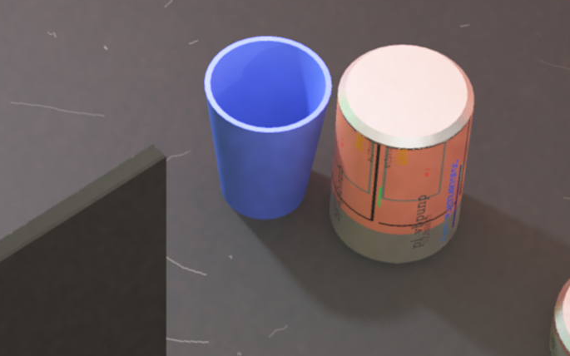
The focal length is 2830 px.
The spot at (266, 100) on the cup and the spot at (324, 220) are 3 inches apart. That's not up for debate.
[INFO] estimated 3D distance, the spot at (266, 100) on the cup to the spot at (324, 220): 3 inches.
